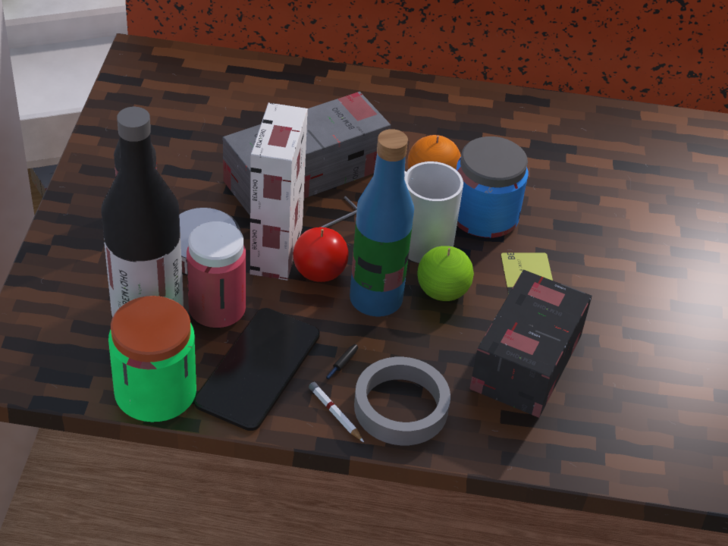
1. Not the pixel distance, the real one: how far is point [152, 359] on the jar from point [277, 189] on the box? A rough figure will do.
24 centimetres
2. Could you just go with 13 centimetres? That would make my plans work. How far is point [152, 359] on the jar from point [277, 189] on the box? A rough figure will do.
24 centimetres
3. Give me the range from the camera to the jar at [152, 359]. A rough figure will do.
130 centimetres
